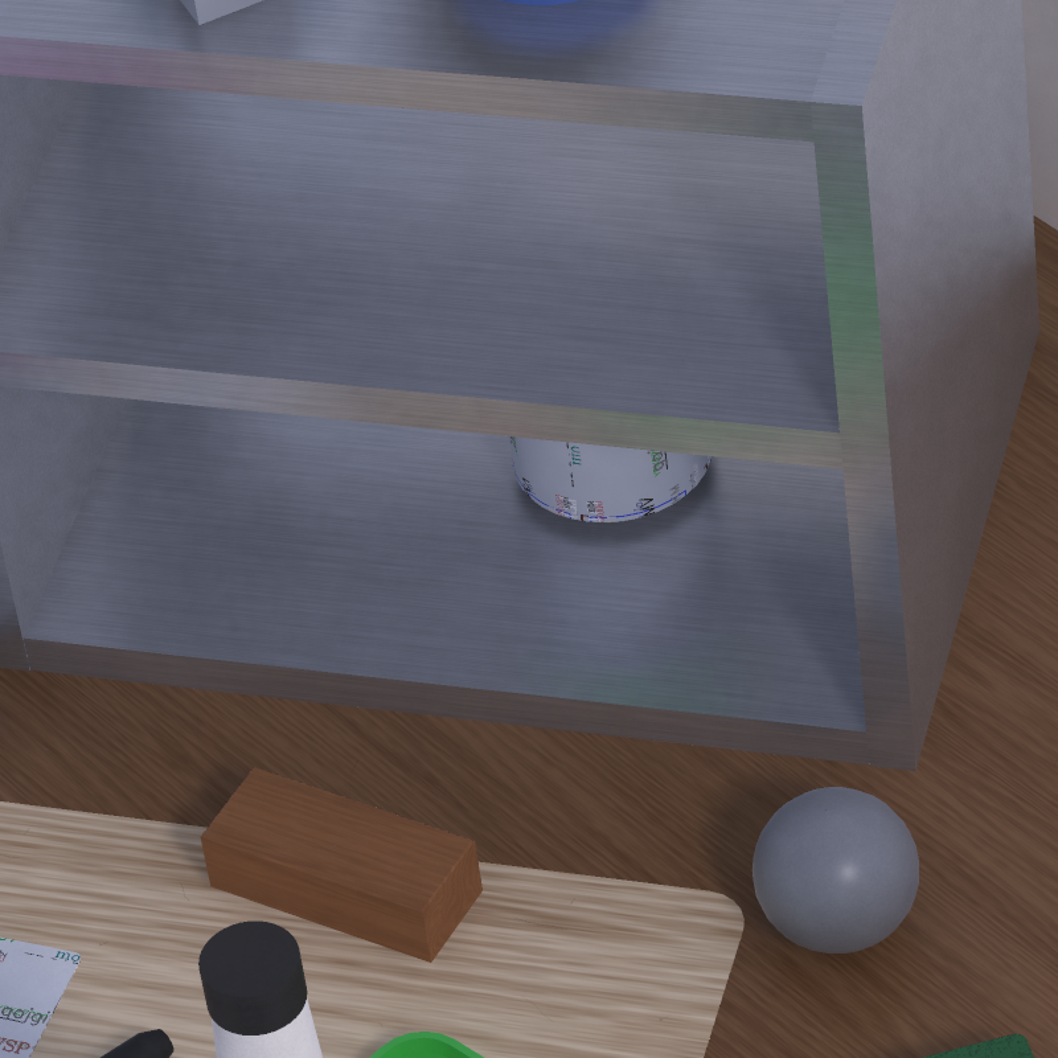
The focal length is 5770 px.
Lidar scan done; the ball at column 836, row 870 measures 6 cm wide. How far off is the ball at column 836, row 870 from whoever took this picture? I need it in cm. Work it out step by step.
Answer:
Physical span ≈ 6.0 cm (your figure)
Edges: (753, 870), (918, 870)
Span in pixels = 918 − 753 = 165 px
Distance from the camera = focal length × physical span / span in pixels = 5770 × 6.0 / 165 = 209.8 cm
